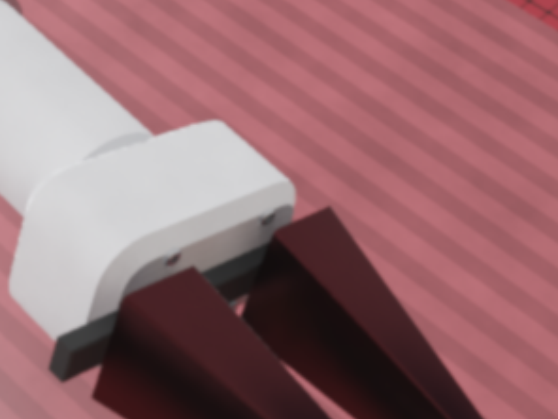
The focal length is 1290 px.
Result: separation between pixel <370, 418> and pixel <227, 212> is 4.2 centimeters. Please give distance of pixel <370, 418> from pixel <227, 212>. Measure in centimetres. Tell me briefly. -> Based on your figure, 4.2 cm.
